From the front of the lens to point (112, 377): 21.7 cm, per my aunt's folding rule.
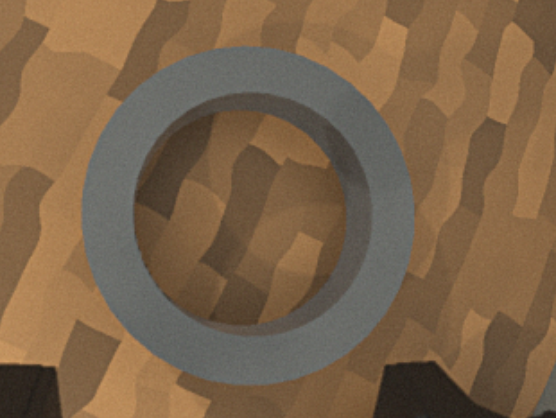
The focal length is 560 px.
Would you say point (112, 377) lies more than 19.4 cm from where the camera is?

Yes

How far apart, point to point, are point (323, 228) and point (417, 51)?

10 cm

